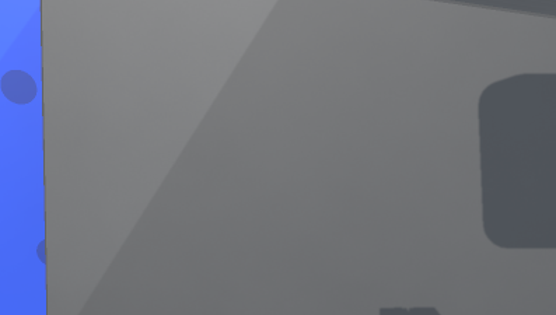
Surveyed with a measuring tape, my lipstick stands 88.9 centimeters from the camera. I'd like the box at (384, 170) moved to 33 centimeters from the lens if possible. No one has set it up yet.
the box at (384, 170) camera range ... 24.7 centimeters
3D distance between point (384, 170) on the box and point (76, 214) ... 10 centimeters
